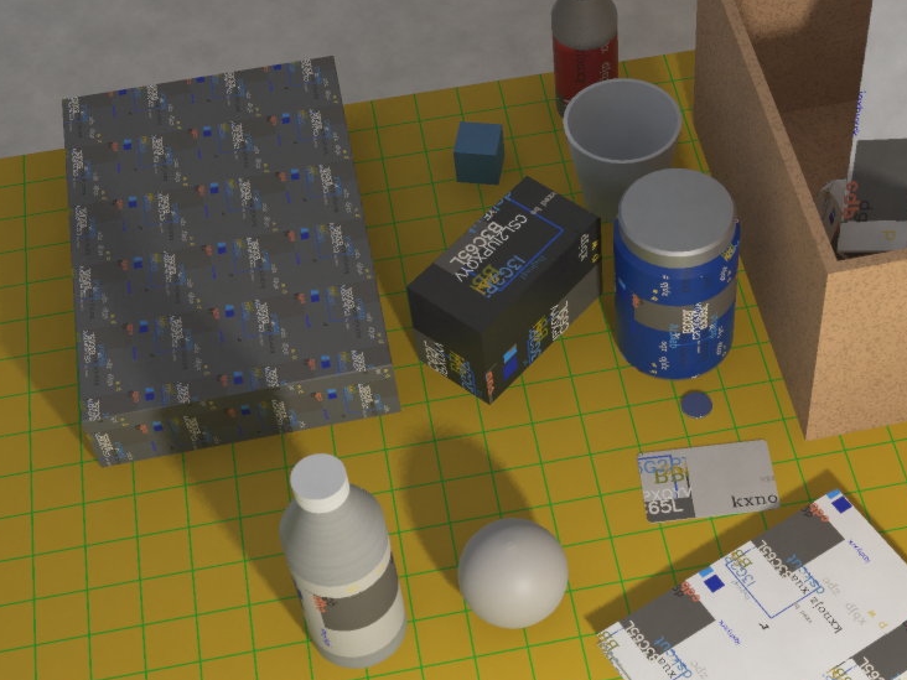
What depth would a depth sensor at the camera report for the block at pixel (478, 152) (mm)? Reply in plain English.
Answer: I'd estimate 1260 mm.
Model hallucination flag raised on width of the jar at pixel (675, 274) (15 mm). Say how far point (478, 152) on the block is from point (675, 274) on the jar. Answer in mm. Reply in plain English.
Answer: ~244 mm
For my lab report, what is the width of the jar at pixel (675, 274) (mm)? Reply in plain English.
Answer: Approximately 77 mm.
